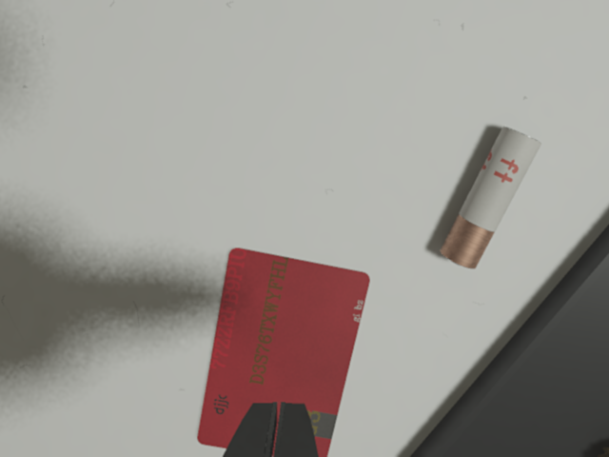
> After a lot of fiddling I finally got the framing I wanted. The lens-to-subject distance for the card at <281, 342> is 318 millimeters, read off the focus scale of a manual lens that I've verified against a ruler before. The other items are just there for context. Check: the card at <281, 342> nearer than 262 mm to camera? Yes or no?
No.
